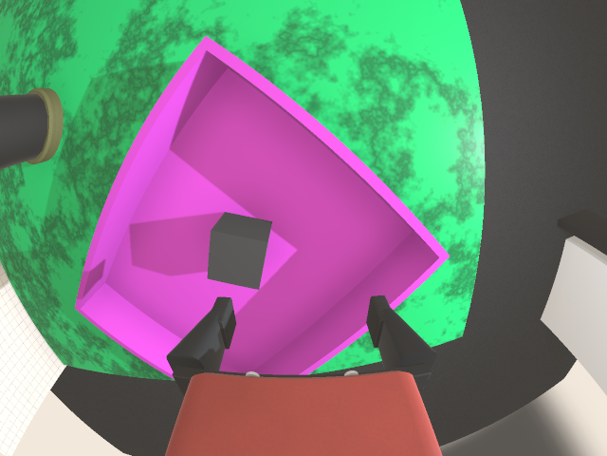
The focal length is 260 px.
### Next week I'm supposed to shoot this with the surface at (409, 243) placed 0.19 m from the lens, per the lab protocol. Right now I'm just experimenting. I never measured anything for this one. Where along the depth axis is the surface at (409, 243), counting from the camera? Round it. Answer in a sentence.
The depth at the surface at (409, 243) is 0.23 m.

